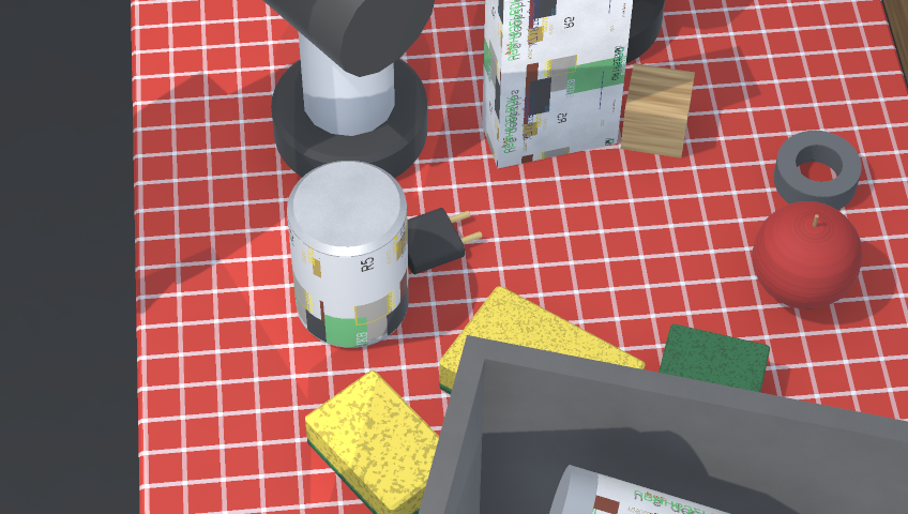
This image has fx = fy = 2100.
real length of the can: 0.13 metres
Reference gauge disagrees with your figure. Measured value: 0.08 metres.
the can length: 0.08 metres
